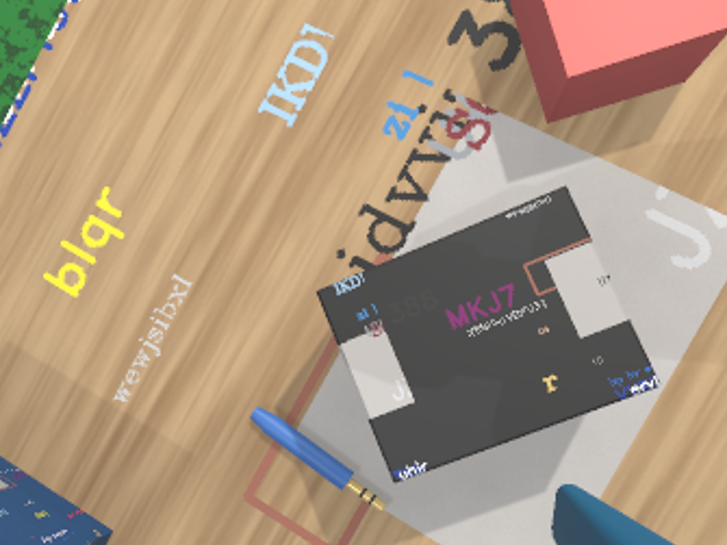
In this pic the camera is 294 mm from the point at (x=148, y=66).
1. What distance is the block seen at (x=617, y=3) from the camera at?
234 mm
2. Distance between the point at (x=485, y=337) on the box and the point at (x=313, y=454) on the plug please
90 mm
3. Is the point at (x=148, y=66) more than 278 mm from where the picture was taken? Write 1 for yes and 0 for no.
1
